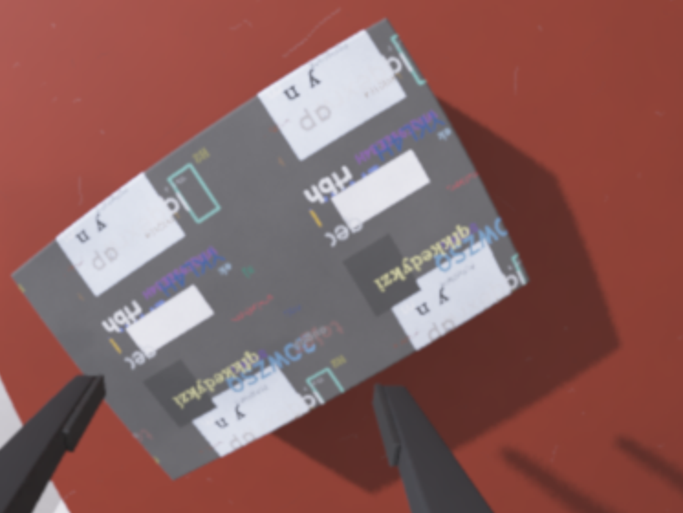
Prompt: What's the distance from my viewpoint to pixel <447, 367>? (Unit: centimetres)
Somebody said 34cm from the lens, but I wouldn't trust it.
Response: 28.7

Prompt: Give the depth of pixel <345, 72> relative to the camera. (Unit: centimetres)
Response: 16.5

